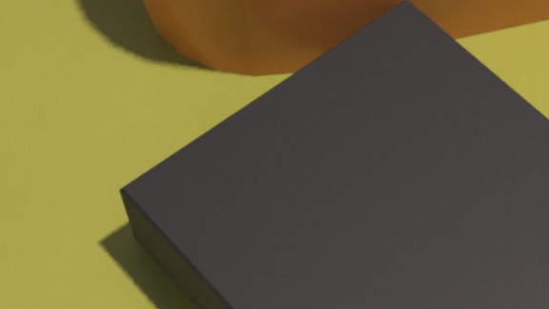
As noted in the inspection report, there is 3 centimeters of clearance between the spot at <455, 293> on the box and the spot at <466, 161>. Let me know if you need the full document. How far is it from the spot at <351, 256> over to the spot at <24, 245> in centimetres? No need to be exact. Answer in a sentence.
Taking depth into account, the spot at <351, 256> and the spot at <24, 245> are 7 centimeters apart.
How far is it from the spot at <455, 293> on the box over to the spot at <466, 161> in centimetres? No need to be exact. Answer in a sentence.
The vector from the spot at <455, 293> on the box to the spot at <466, 161> has a length of 3 centimeters.
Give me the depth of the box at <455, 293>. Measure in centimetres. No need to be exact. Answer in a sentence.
The camera sees the box at <455, 293> at a depth of 22 centimeters.
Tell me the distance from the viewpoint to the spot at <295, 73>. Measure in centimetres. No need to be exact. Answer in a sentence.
The spot at <295, 73> sits 25 centimeters from the camera.
